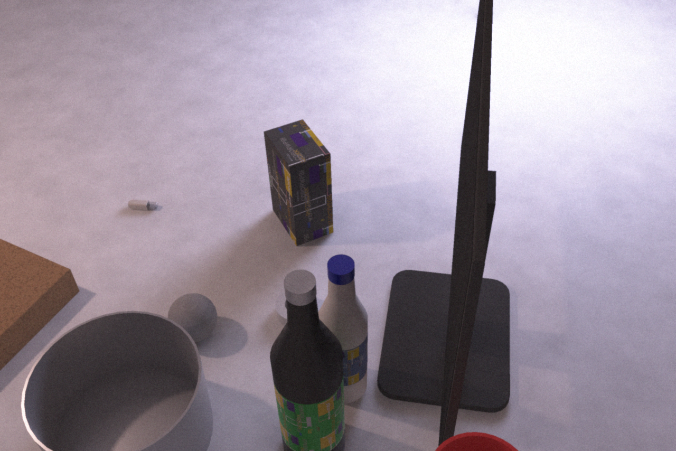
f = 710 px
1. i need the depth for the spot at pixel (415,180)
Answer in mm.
1218 mm
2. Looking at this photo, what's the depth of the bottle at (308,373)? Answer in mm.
711 mm
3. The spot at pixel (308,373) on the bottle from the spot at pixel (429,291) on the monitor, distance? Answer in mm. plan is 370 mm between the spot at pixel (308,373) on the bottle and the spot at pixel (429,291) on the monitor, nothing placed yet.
360 mm
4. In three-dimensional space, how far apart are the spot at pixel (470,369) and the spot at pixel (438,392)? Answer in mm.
56 mm
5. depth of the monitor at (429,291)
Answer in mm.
1028 mm
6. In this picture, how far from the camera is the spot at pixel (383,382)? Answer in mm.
922 mm
